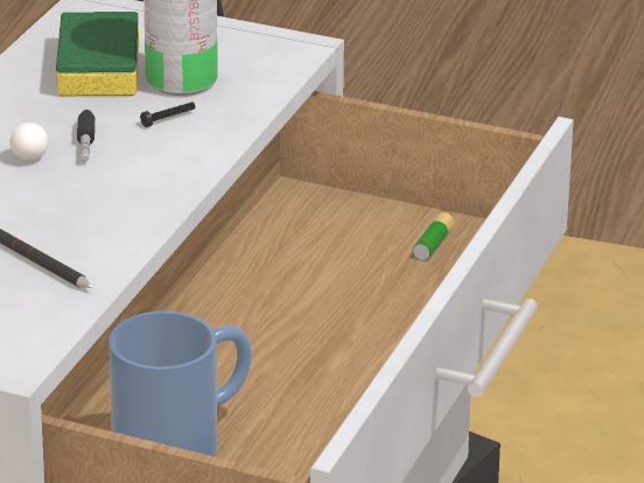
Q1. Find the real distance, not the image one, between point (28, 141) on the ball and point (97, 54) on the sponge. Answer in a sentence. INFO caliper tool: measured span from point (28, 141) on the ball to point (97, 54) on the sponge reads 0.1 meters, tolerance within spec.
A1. The direct distance between point (28, 141) on the ball and point (97, 54) on the sponge works out to 0.1 meters.

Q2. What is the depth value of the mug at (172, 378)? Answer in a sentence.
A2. The camera sees the mug at (172, 378) at a depth of 1.43 meters.

